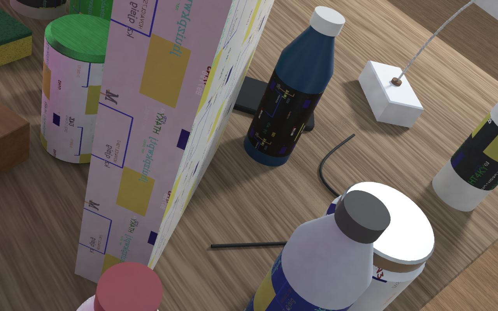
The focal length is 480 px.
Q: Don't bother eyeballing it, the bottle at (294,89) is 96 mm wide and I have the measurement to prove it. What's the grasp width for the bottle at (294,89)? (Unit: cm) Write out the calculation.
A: Physical size ≈ 9.6 cm (from the question)
So the width is 9.6 cm.
